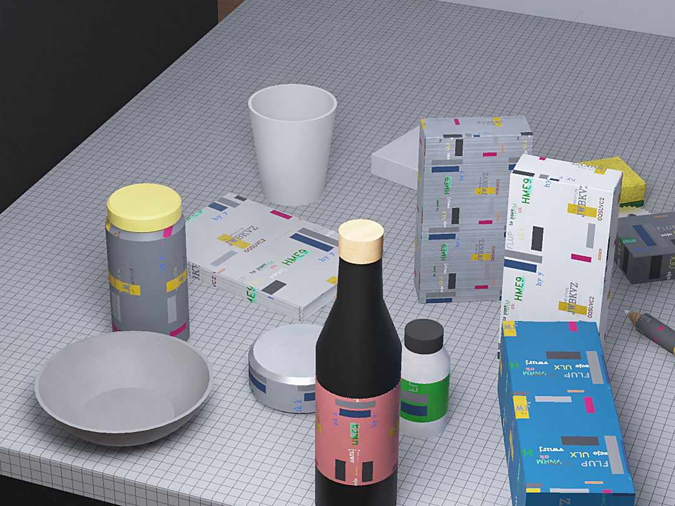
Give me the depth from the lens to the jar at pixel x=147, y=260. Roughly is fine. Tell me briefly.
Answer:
Around 1.3 m.
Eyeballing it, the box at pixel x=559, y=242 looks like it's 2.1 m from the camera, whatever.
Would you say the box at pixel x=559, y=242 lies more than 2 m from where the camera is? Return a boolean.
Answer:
false
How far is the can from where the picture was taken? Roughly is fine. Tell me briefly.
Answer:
I'd say 1.3 m.
